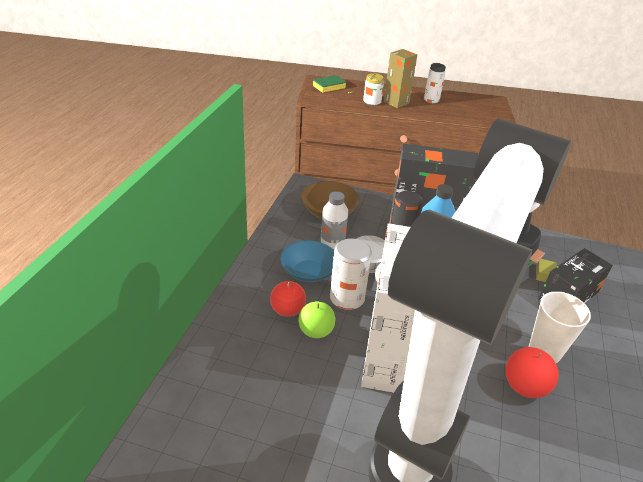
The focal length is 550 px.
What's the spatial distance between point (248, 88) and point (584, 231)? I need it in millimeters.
2422 mm
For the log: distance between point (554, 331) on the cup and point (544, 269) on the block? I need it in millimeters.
250 mm
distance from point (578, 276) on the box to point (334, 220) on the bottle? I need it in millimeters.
475 mm
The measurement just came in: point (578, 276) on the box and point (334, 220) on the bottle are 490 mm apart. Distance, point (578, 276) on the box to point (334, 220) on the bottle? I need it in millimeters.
490 mm
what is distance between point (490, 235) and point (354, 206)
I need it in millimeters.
775 mm
